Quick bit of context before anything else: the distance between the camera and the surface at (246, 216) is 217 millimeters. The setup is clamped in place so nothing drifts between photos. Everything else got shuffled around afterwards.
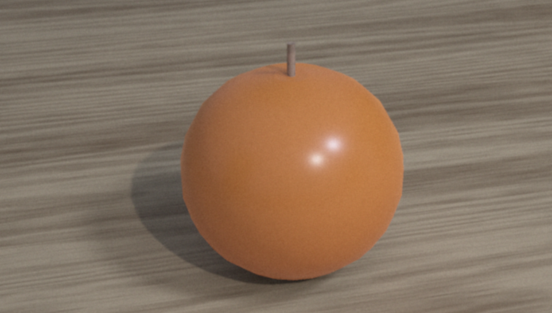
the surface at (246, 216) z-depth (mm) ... 217
